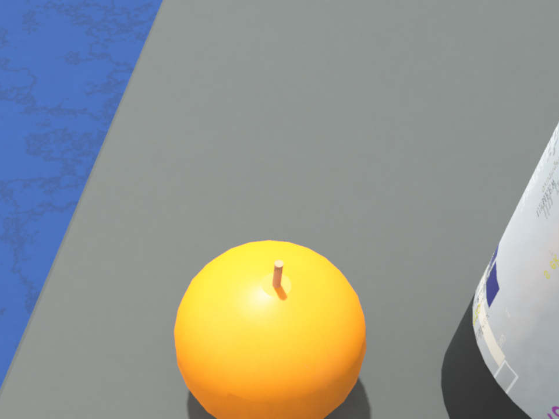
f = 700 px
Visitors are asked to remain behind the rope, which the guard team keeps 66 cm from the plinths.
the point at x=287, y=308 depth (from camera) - 20 cm
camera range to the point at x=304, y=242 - 28 cm
